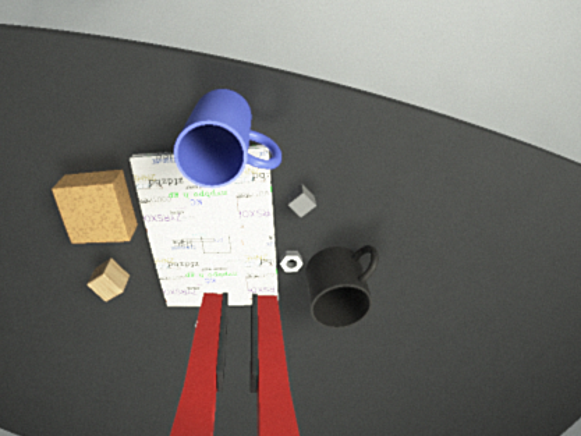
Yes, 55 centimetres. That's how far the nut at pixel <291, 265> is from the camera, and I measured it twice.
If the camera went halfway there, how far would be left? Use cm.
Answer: That comes to 27.5 centimetres.
